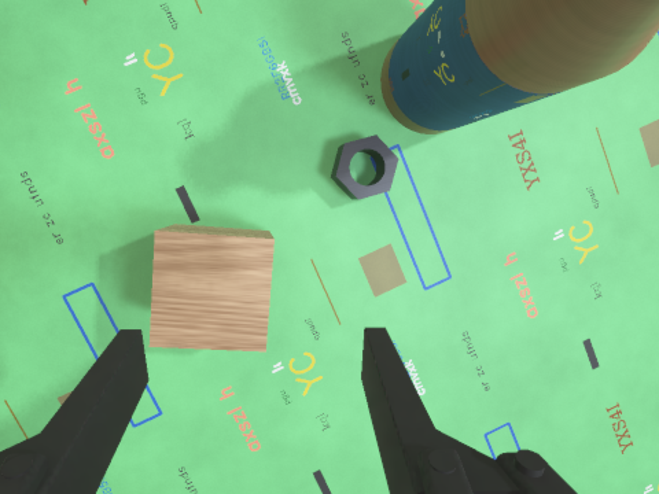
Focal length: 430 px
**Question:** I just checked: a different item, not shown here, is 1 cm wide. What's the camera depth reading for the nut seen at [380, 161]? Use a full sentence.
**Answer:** The range from the camera to the nut seen at [380, 161] is 25 cm.

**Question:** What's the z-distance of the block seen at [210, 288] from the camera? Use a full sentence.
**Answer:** The z-distance from the camera to the block seen at [210, 288] is 20 cm.

